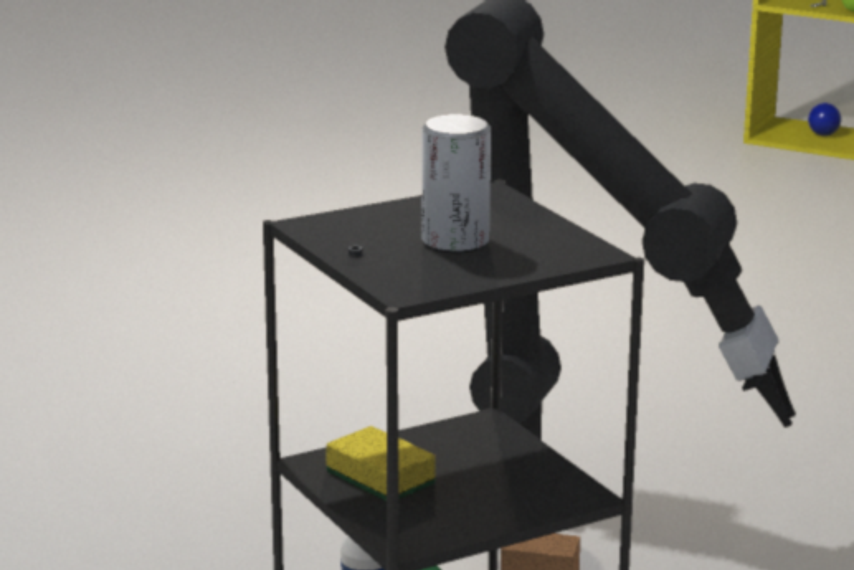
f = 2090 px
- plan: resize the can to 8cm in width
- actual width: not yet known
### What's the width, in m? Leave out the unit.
0.06

